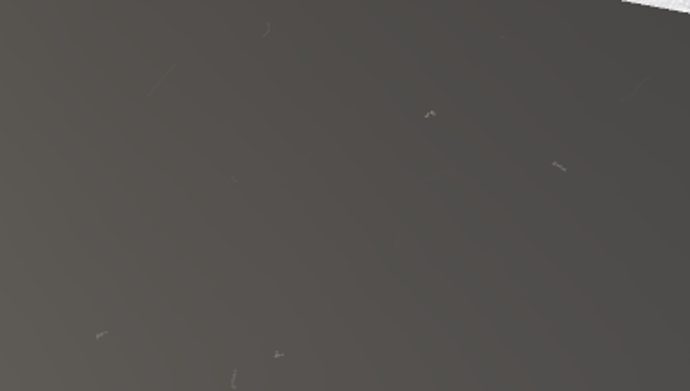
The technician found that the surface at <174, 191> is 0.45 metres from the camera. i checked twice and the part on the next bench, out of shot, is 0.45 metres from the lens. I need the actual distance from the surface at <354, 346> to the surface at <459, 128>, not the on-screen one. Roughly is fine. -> Roughly 0.12 metres.
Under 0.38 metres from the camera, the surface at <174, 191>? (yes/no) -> No.
